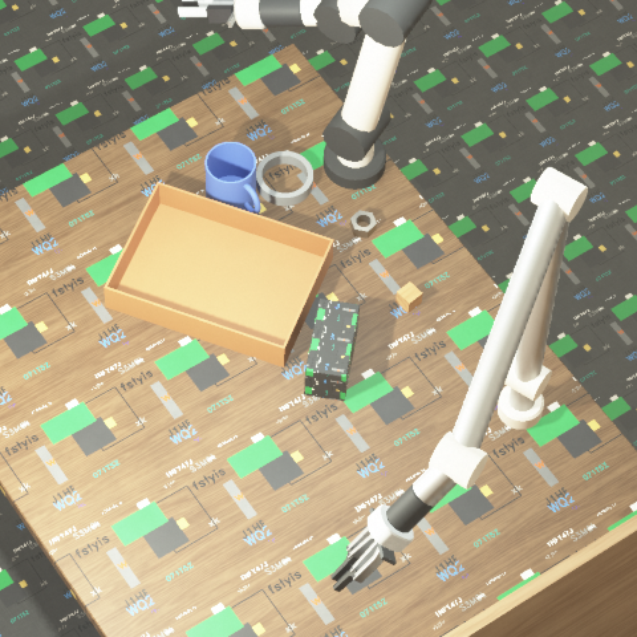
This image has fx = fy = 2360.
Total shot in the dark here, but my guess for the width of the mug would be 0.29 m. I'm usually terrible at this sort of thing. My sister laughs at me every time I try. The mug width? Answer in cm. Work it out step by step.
Distance: about 383.7 cm
Edges: (206, 178), (255, 178)
Size in the image = 255 - 206 = 49 px
True size = distance * size in the image / focal length = 383.7 * 49 / 2360 = 8.0 cm
